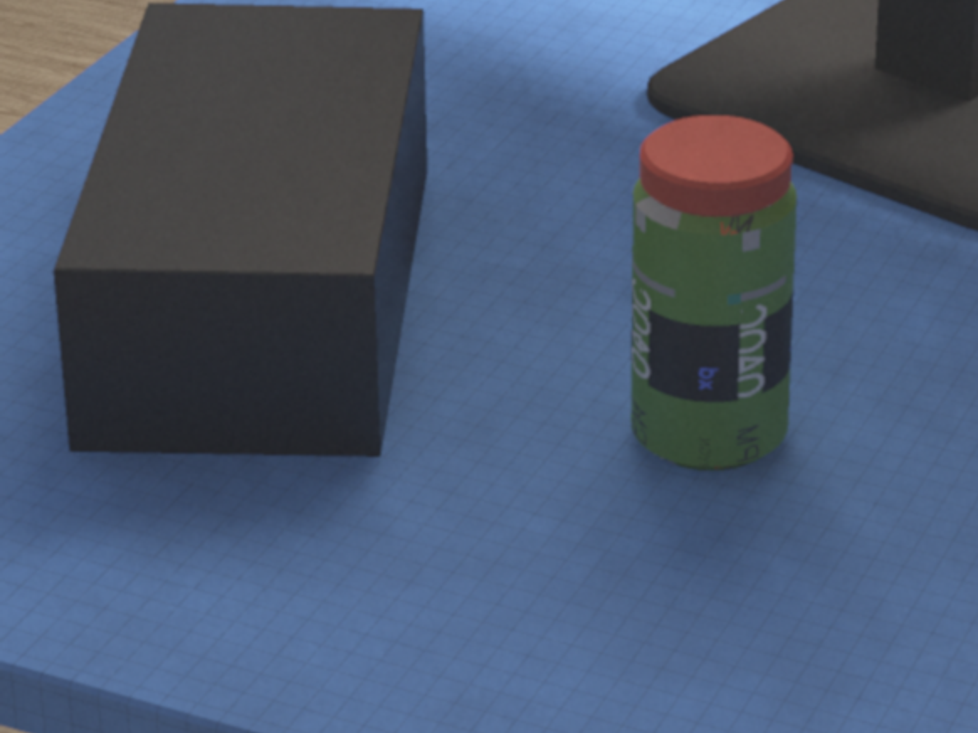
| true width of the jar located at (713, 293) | 0.06 m |
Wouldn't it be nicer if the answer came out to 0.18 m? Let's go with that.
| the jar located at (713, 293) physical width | 0.06 m |
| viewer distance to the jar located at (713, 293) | 1.25 m |
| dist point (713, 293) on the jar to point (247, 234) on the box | 0.19 m |
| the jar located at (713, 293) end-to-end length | 0.14 m |
